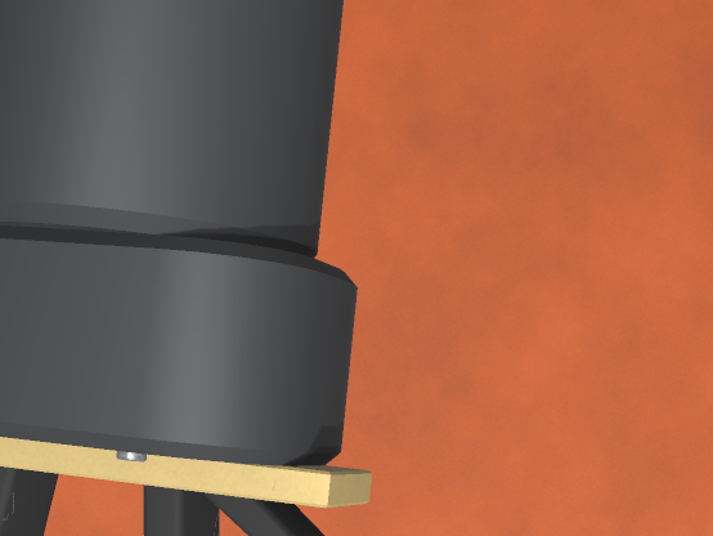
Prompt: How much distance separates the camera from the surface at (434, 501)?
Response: 56.6 cm

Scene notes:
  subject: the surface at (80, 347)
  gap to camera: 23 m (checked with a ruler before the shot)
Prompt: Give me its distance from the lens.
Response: It looks closer to 22.6 cm, so I'd double-check that 23 m.

